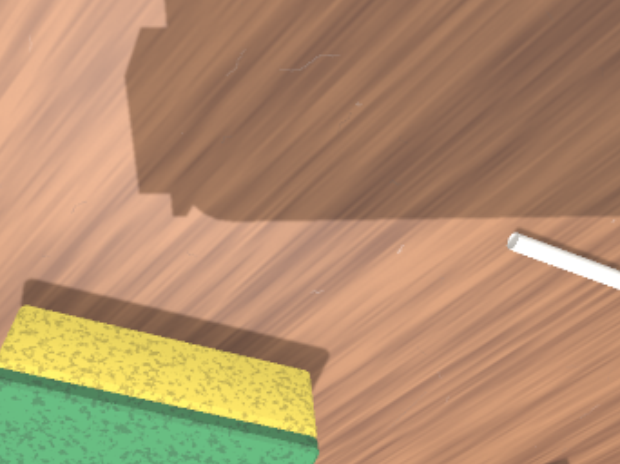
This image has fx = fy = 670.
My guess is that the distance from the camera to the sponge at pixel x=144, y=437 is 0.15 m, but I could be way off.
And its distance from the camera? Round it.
0.16 m
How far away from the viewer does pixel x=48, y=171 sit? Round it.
0.16 m
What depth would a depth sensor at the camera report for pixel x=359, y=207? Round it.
0.18 m
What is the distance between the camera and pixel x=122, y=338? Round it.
0.18 m
